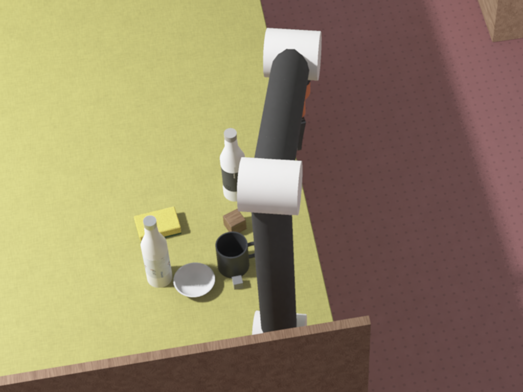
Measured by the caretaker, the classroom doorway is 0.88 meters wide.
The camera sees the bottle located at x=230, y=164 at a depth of 3.39 meters.
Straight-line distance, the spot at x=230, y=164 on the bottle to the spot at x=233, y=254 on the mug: 0.22 meters.
